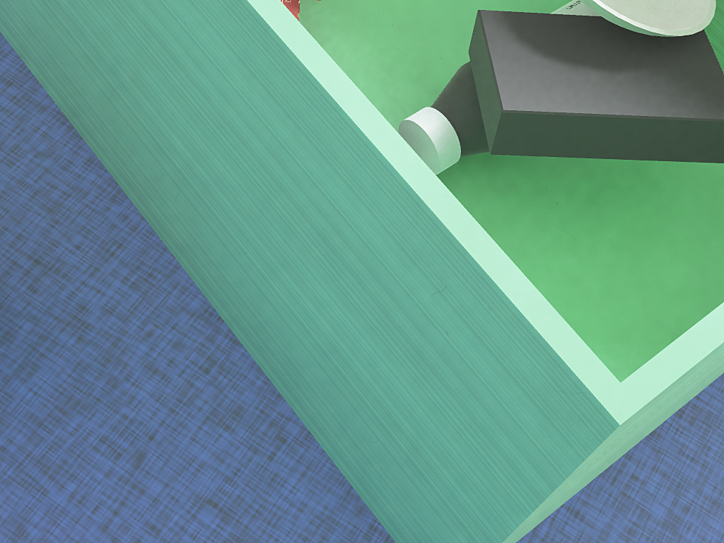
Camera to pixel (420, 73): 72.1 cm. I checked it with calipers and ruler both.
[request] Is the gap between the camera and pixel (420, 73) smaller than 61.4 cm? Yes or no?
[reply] No.
